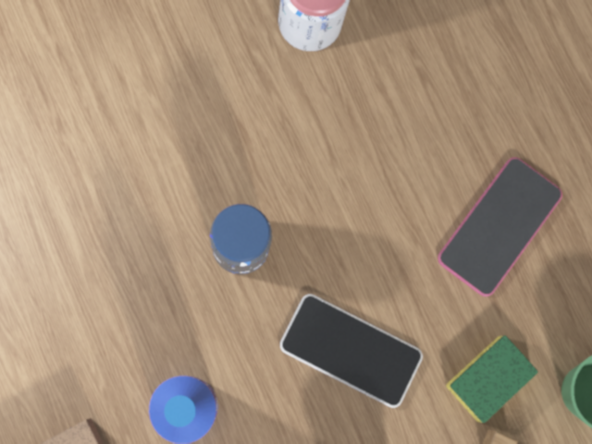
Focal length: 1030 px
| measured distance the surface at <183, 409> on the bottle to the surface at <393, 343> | 287 millimetres |
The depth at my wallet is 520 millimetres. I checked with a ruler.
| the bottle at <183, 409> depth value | 994 millimetres |
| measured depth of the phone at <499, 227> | 1202 millimetres |
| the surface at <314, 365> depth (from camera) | 1166 millimetres |
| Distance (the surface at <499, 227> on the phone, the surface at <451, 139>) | 118 millimetres |
